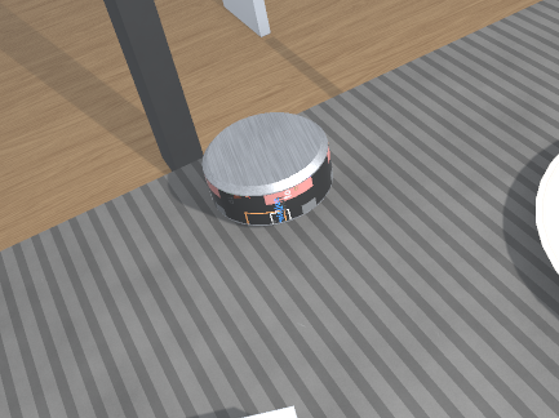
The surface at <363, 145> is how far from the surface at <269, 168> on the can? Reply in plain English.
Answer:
roughly 9 cm
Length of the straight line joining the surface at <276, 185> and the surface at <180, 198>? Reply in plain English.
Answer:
They're about 9 cm apart.
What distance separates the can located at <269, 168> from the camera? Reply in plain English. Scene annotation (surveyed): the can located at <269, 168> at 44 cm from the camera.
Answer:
The camera is 44 cm from the can located at <269, 168>.
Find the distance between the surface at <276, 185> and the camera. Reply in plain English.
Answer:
It's 43 cm away.
